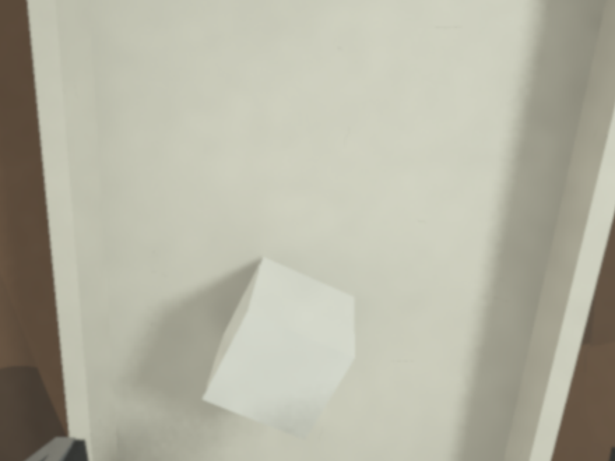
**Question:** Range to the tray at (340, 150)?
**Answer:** It's roughly 174mm from the lens.

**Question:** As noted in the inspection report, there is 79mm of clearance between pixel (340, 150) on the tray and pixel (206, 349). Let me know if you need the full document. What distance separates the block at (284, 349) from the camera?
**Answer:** Depth: 166mm.

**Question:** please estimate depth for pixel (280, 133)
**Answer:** That's 173mm.

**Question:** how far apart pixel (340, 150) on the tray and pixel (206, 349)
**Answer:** I get 79mm.

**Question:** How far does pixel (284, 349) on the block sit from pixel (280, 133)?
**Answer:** I get 58mm.

